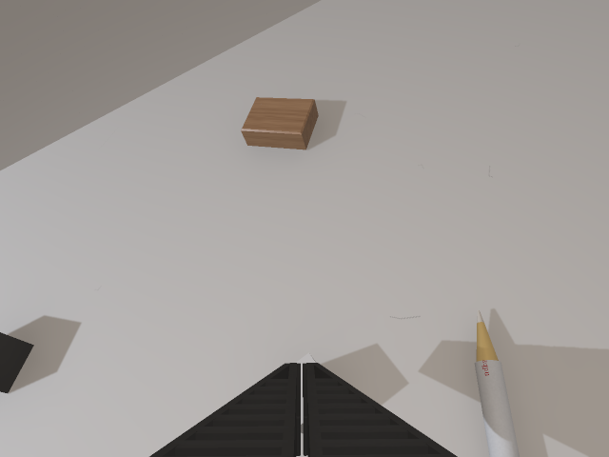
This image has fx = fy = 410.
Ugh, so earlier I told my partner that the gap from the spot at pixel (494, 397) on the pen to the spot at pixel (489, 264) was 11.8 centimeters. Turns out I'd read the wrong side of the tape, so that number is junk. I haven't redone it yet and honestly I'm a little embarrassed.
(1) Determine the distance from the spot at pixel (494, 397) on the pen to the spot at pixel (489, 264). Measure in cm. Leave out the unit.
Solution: 6.4
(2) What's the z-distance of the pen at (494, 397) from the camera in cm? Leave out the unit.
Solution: 16
